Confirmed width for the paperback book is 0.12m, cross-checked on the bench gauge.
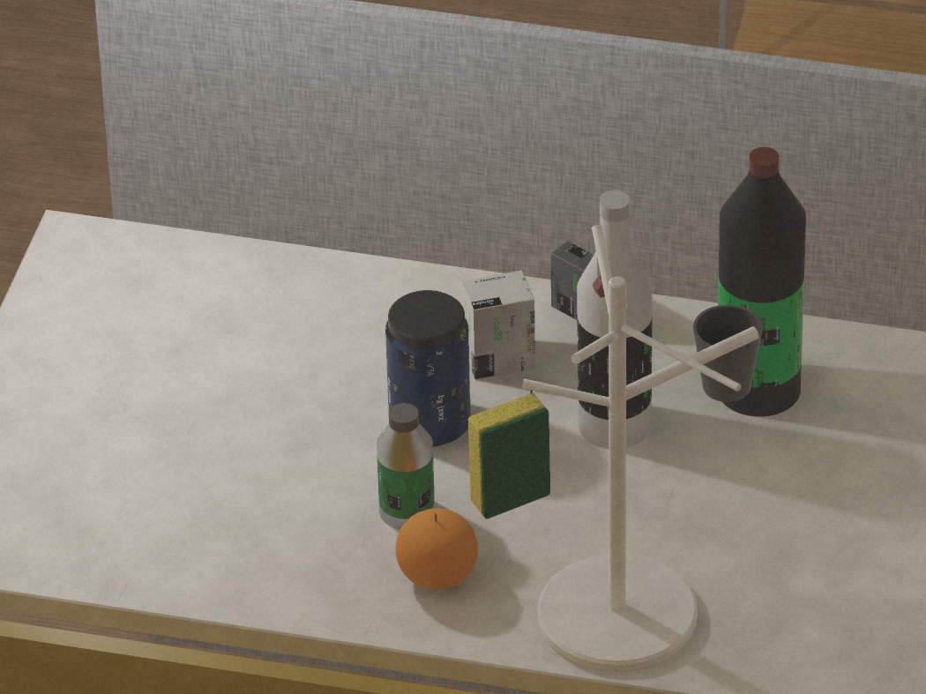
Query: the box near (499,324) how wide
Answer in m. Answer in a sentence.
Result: The box near (499,324) measures 0.07m across.
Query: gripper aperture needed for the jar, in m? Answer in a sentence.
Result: Edge to edge, the jar spans 0.08m.
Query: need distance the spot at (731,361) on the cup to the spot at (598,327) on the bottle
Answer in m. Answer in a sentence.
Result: The vector from the spot at (731,361) on the cup to the spot at (598,327) on the bottle has a length of 0.26m.
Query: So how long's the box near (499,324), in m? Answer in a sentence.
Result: The overall length of the box near (499,324) works out to 0.11m.
